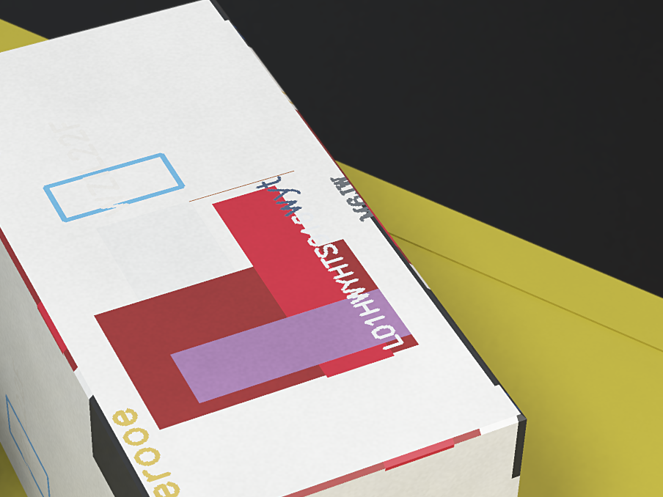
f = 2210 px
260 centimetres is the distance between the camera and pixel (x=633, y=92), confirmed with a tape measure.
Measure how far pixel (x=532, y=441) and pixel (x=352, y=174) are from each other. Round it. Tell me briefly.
It comes to 9 centimetres.

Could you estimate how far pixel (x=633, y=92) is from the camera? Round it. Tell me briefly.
The depth is 260 centimetres.

